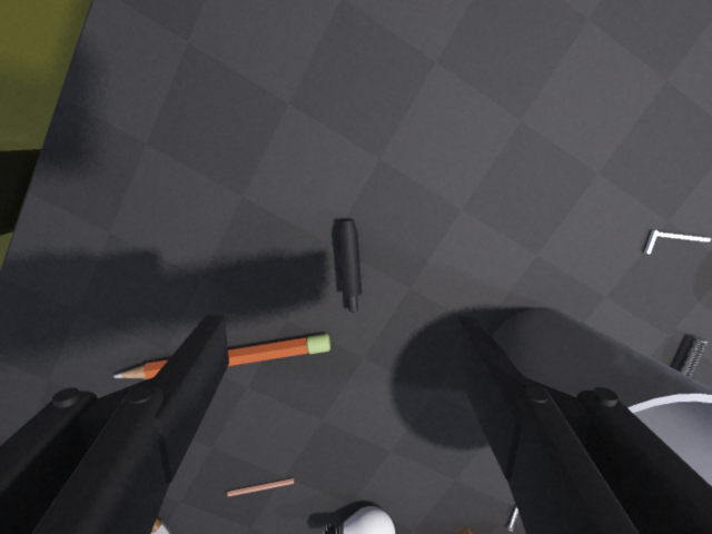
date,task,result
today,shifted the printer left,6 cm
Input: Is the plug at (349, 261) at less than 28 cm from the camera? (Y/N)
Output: Y
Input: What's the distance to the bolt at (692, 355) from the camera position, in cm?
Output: 24.2 cm
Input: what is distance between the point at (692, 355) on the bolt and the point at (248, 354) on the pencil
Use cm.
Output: 26.6 cm
